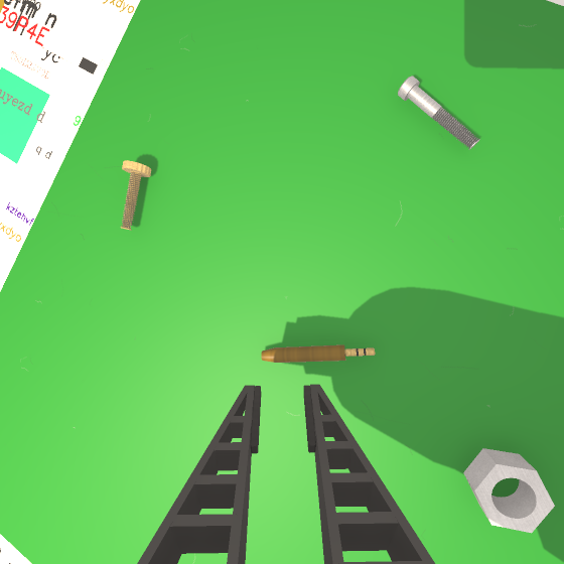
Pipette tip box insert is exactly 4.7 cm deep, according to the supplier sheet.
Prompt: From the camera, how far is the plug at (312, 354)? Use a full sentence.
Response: The plug at (312, 354) is at a depth of 15.6 cm.

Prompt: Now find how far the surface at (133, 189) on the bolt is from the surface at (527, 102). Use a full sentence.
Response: In the real scene, the surface at (133, 189) on the bolt and the surface at (527, 102) are separated by 19.8 cm, point to point.

